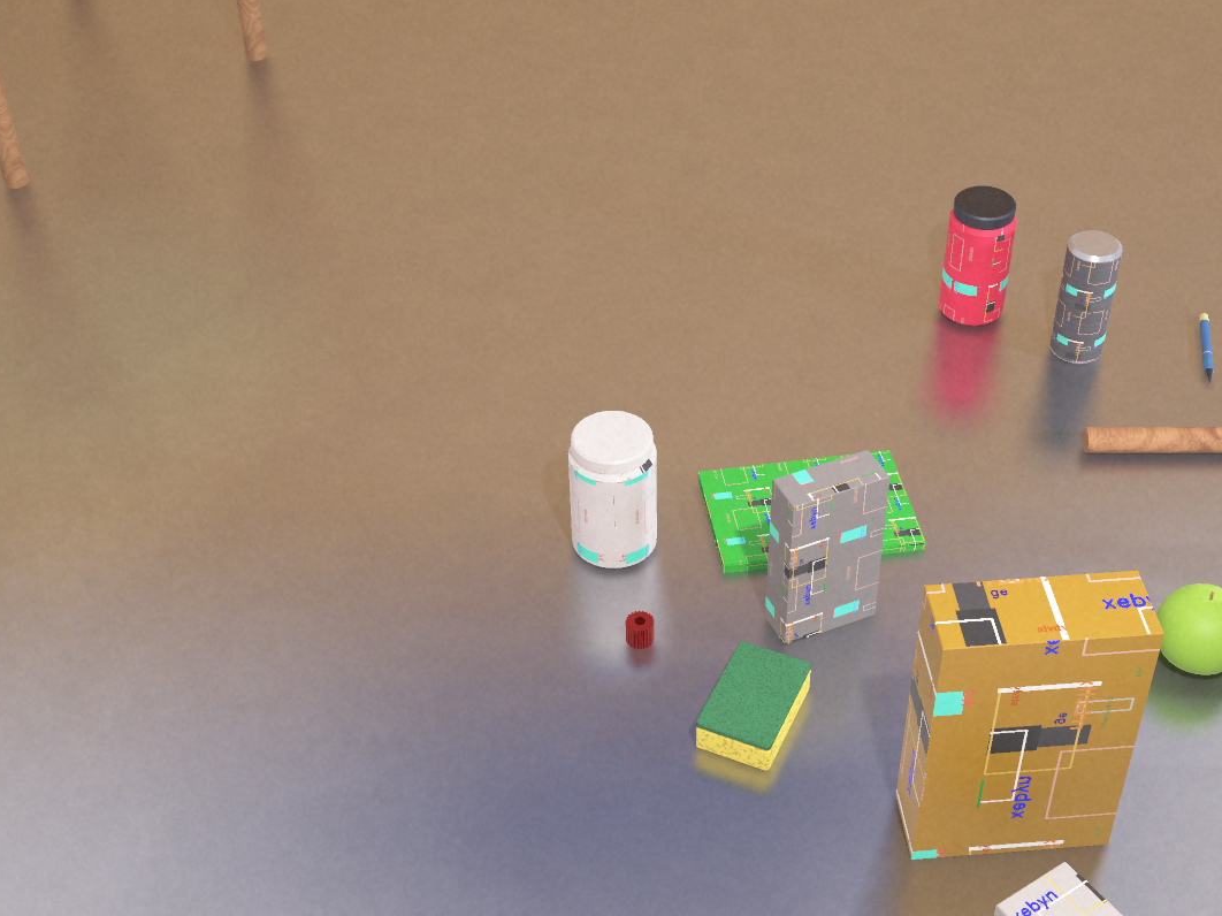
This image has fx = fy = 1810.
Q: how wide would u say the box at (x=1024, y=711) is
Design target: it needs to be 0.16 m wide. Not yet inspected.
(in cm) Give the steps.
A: Depth ≈ 132.7 cm
Edge pixels: (906, 723), (1144, 706)
Apparent span = √((1144 − 906)² + (723 − 706)²) = 239 px
Real span = depth × apparent span ÷ focal length = 132.7 × 239 ÷ 1810 = 17.5 cm
